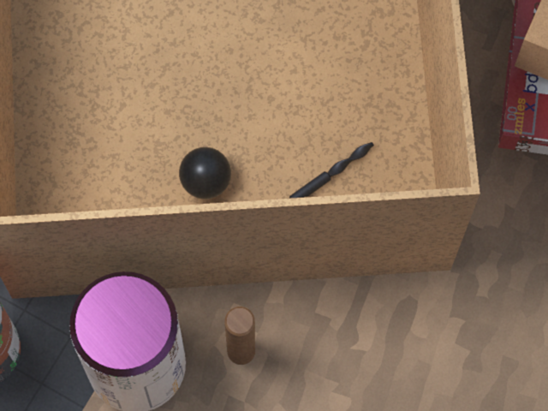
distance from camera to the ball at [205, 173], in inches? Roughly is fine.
~47 inches
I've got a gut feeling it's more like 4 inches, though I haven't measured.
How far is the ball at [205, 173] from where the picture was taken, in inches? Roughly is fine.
~47 inches
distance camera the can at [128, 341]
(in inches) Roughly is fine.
~42 inches
